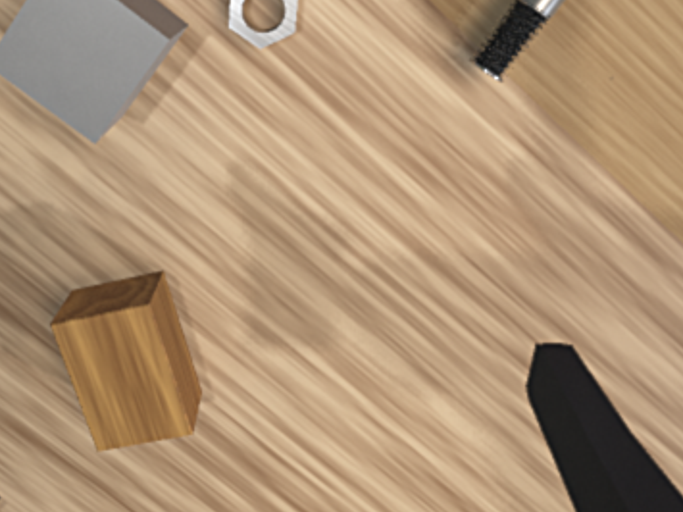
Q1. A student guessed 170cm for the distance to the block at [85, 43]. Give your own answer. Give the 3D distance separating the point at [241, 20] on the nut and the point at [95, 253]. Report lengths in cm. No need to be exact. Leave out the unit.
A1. 9

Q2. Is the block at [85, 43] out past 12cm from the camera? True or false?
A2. True

